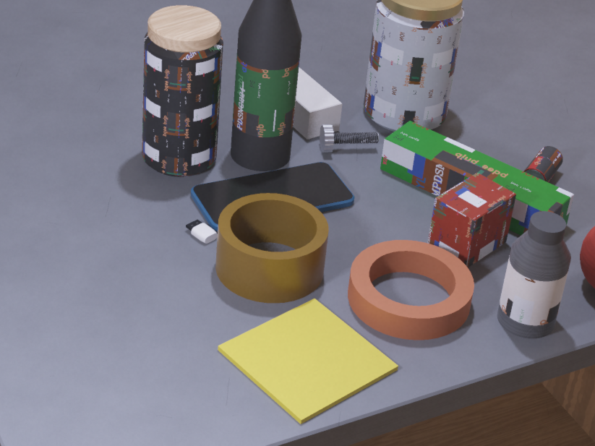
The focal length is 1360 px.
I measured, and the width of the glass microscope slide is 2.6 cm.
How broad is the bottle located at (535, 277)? 5 cm
